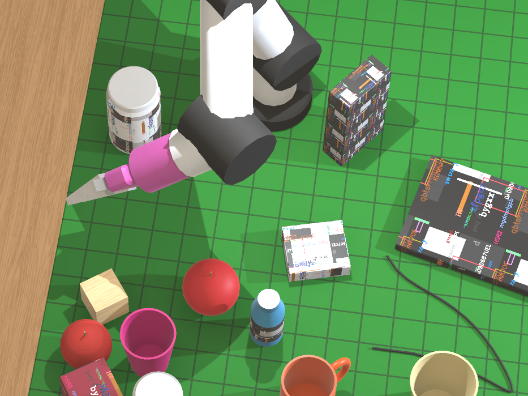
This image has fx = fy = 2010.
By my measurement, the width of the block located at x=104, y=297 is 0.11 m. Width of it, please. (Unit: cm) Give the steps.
Real size = 11.0 cm (from the question)
Answer: 11.0 cm
